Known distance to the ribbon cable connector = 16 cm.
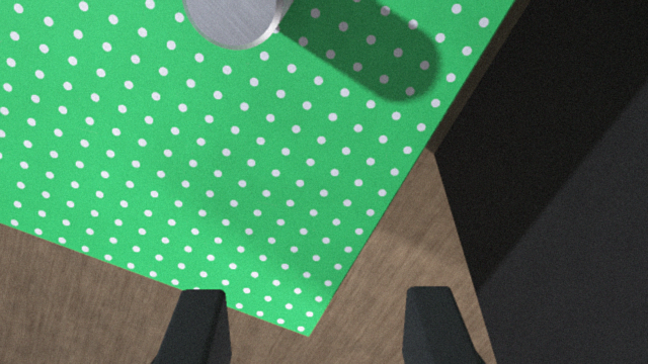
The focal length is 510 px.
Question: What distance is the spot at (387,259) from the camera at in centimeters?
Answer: 158.4

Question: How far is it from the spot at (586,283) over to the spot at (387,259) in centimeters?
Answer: 94.5

